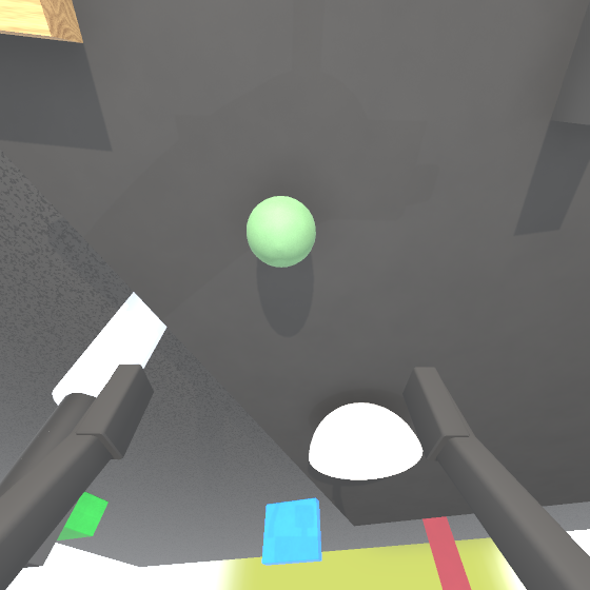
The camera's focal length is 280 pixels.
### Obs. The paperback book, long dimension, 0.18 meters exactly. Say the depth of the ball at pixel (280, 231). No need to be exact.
About 0.2 meters.

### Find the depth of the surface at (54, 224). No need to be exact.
About 0.94 meters.

